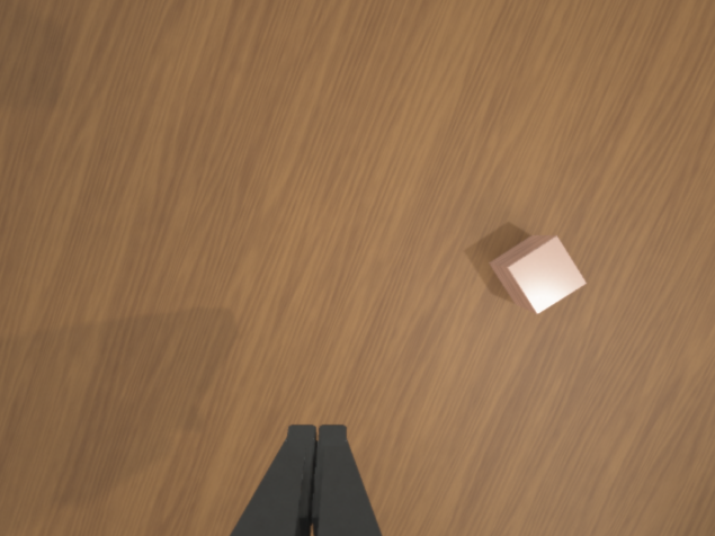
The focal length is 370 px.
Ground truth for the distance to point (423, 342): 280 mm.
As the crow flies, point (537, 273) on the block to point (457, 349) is 82 mm.
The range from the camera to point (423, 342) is 280 mm.
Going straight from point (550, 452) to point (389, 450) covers 123 mm.
